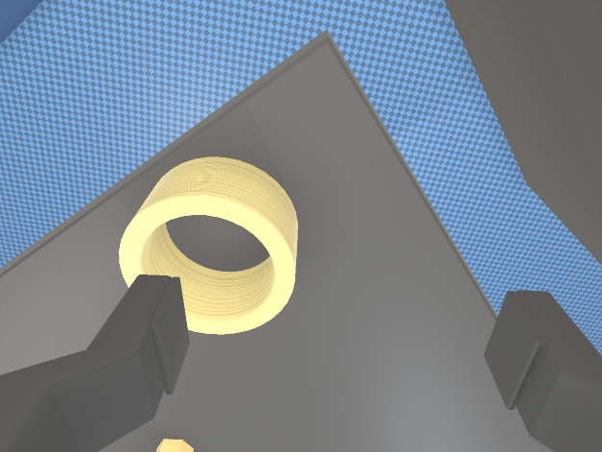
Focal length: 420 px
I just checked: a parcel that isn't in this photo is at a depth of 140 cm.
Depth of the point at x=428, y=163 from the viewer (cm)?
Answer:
About 101.4 cm from the camera.
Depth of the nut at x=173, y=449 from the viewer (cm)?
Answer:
Approximately 40.5 cm.
